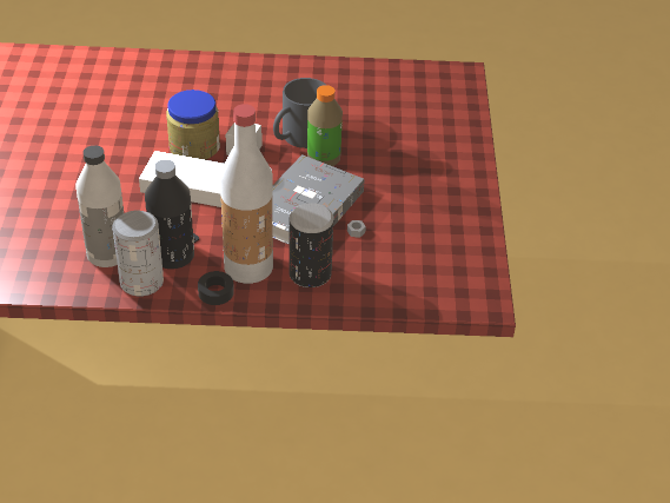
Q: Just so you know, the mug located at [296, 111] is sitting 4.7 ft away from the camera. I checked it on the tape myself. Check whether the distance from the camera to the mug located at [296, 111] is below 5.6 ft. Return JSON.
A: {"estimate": true}
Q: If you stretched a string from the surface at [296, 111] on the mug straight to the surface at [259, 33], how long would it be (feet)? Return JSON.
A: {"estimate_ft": 4.4}
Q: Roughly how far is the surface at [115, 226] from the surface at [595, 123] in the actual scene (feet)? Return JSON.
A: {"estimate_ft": 5}
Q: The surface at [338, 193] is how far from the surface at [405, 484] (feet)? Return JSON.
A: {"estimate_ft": 2.1}
